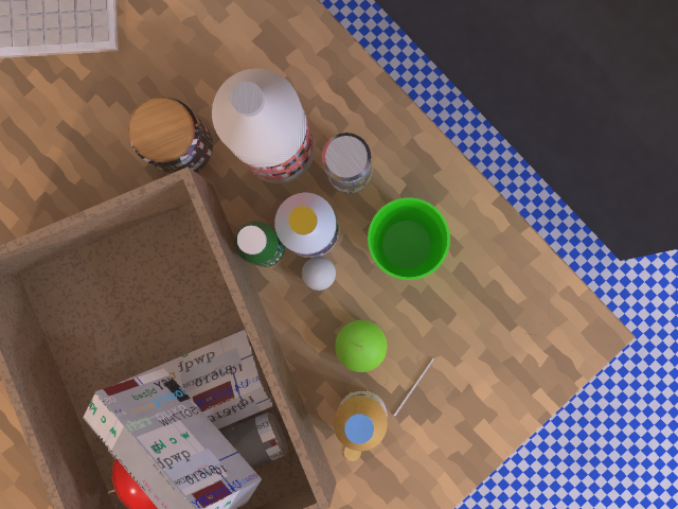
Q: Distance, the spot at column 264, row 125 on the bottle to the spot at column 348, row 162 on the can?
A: 15.8 centimeters
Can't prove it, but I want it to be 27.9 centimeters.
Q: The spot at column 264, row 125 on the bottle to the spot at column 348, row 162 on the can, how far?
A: 15.8 centimeters
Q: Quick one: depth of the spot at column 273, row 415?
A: 131.1 centimeters
